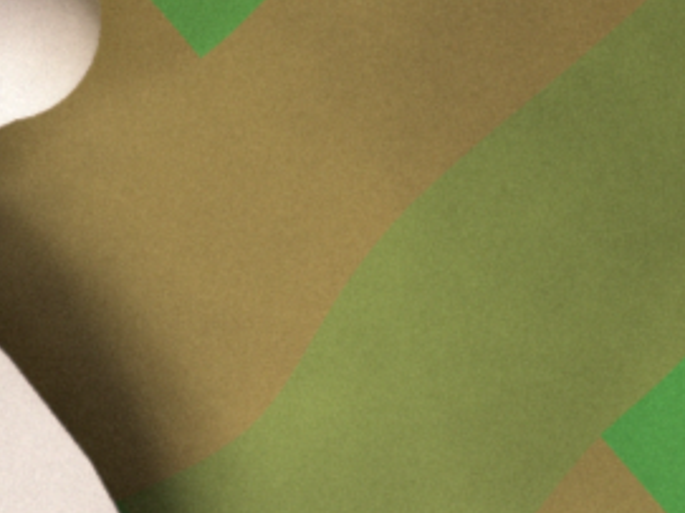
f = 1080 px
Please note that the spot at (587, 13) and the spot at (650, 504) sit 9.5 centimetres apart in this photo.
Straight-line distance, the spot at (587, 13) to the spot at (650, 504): 9.5 centimetres.
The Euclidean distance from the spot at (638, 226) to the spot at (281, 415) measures 7.8 centimetres.
